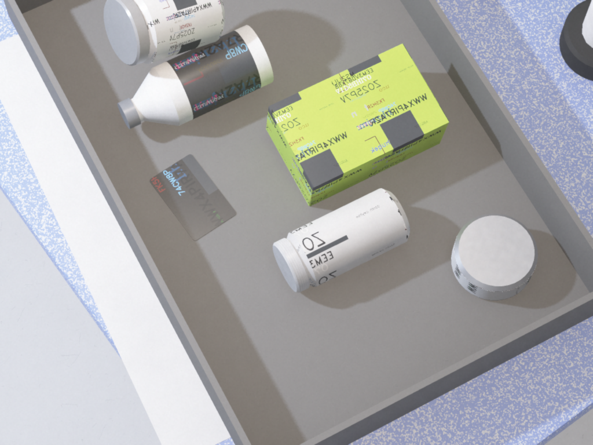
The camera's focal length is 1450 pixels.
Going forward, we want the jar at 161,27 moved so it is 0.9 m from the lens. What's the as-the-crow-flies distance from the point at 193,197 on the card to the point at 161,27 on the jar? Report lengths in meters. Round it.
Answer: Around 0.2 m.
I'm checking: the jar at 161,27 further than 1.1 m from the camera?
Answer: Yes.
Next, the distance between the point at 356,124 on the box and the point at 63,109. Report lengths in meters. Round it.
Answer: Around 0.3 m.
